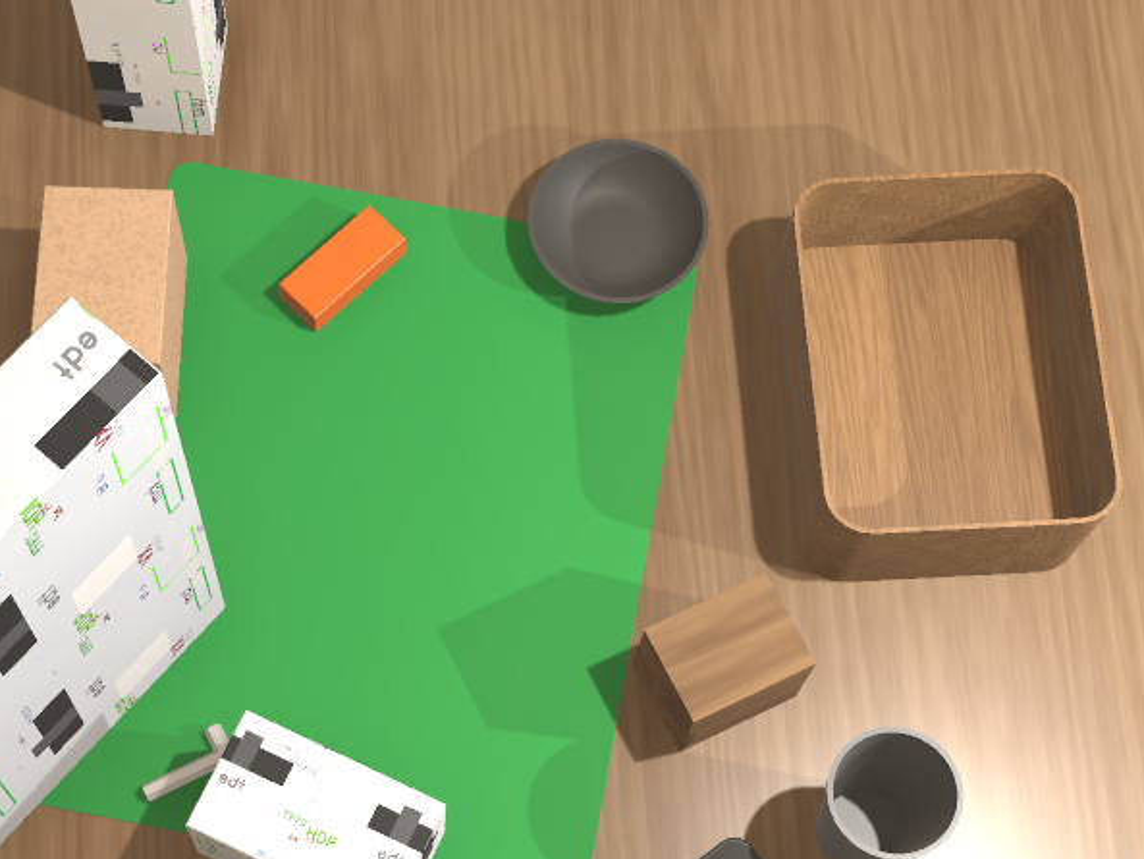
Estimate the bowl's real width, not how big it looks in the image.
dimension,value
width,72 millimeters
72 millimeters.
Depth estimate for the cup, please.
847 millimeters.
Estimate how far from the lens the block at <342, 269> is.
896 millimeters.
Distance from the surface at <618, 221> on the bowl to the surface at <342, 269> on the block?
117 millimeters.
